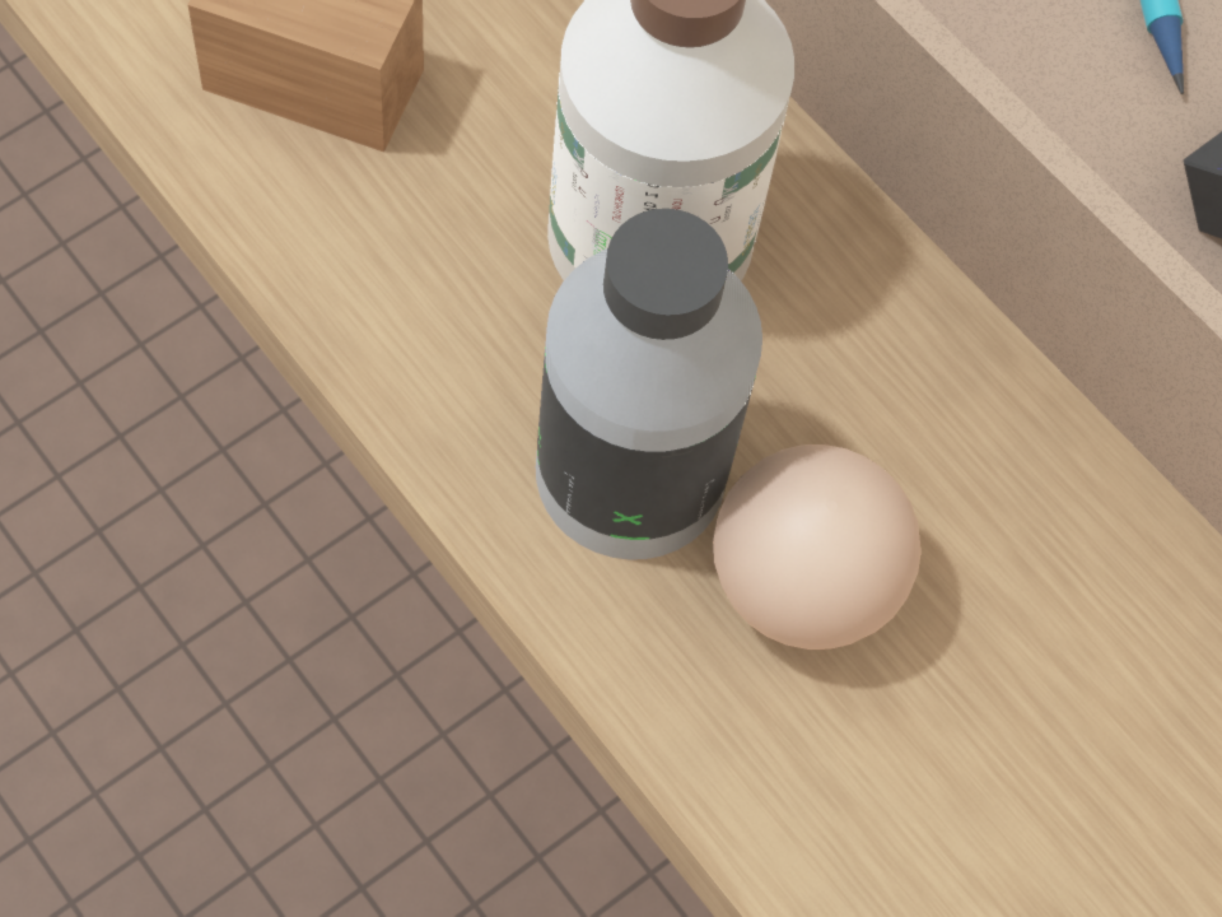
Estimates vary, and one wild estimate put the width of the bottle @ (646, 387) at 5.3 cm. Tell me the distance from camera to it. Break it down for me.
Physical span ≈ 5.4 cm
Opposite edges: (542, 373), (750, 393)
Span in the image = sqrt((750 - 542)^2 + (393 - 373)^2) = 209 px
Focal length ≈ 2310 px
Distance = focal length * physical span / span in the image = 2310 * 5.4 / 209 = 59.7 cm
